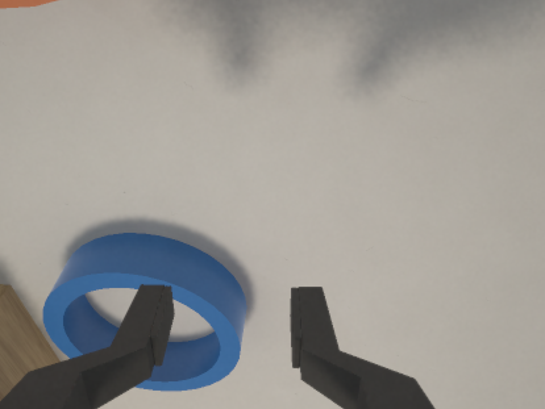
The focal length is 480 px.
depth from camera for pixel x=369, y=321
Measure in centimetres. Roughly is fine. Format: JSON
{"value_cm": 25}
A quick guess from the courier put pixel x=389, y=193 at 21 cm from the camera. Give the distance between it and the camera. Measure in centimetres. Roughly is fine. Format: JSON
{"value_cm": 19}
